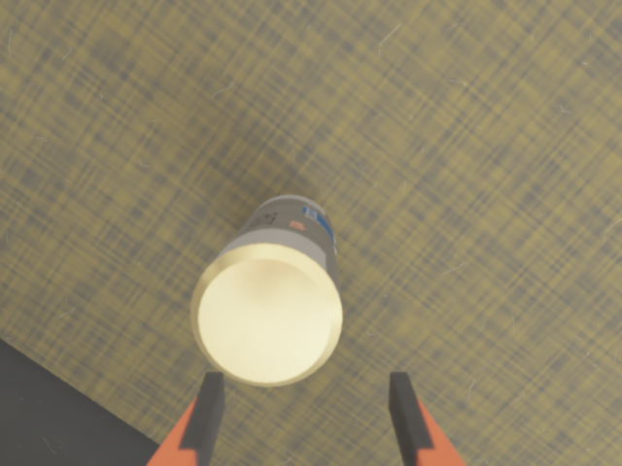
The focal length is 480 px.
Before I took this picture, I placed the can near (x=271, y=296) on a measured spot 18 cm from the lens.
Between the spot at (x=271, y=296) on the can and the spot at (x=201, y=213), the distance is 16 cm.
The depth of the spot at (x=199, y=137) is 32 cm.
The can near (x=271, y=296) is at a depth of 18 cm.
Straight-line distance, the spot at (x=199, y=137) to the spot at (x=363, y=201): 12 cm.
